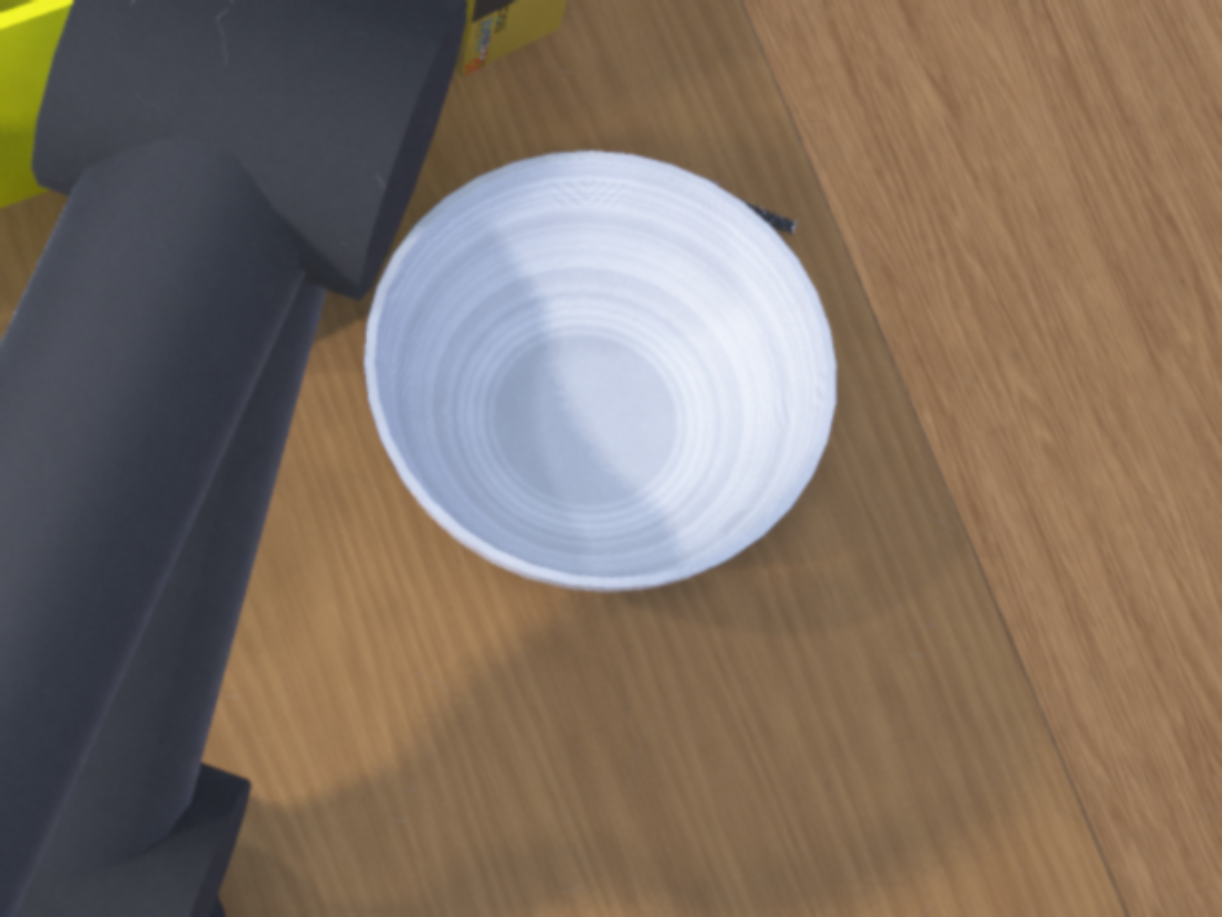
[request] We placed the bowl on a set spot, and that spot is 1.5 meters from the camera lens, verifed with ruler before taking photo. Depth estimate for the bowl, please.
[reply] 1.5 meters
